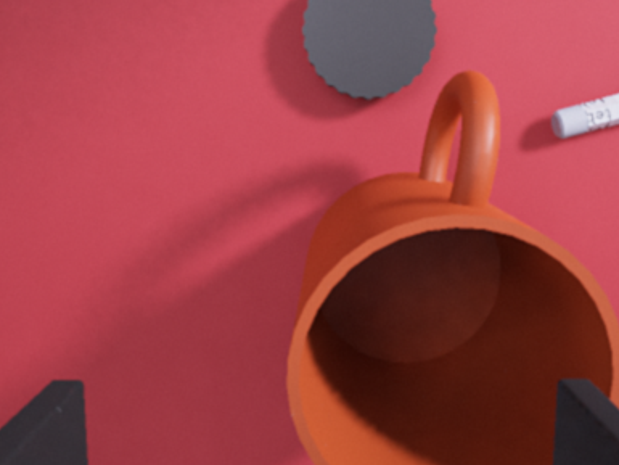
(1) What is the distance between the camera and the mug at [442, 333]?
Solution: 0.245m.
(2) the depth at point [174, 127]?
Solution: 0.236m.
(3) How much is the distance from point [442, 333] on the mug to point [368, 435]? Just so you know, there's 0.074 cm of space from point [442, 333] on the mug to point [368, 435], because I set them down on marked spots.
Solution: 0.074 cm can't be right. It looks like about 0.074m.
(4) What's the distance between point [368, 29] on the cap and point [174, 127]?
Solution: 0.086m.
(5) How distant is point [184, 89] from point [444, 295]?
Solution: 0.134m.
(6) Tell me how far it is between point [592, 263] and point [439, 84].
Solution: 0.097m.
